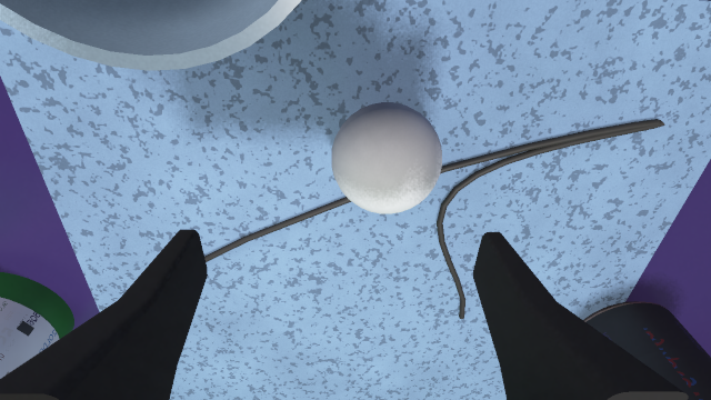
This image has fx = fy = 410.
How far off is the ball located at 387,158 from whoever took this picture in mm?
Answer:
The camera sees the ball located at 387,158 at a depth of 138mm.
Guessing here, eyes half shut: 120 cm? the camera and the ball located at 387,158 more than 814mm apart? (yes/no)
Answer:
No.
